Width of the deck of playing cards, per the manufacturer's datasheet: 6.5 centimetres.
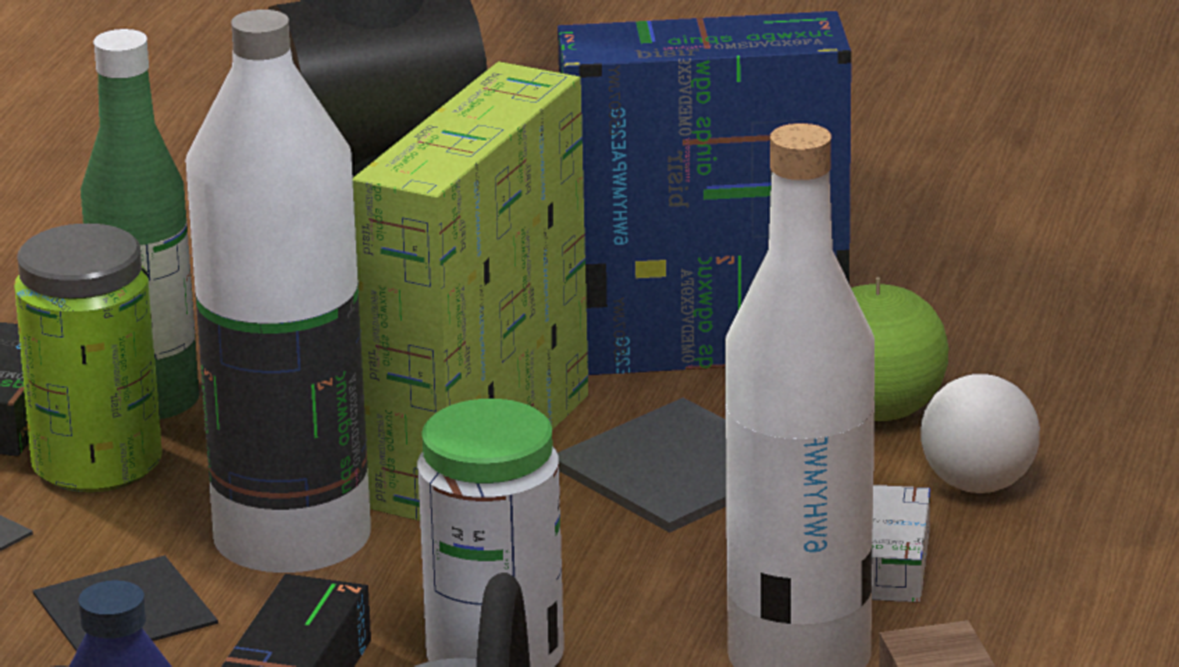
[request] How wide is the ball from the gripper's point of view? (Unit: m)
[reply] 0.06 meters
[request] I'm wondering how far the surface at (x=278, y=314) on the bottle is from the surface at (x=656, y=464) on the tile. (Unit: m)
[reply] Approximately 0.27 meters.
